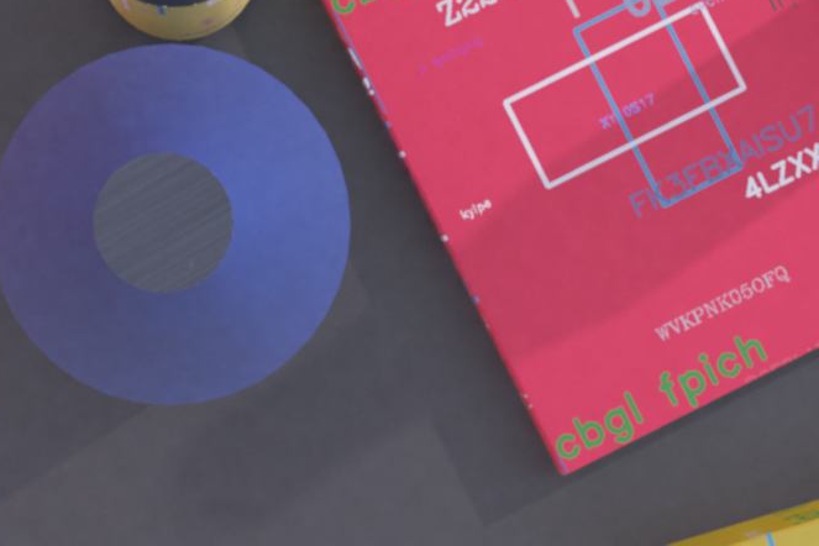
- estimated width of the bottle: 3.4 in
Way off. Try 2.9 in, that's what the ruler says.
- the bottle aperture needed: 2.9 in
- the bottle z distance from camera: 18.8 in
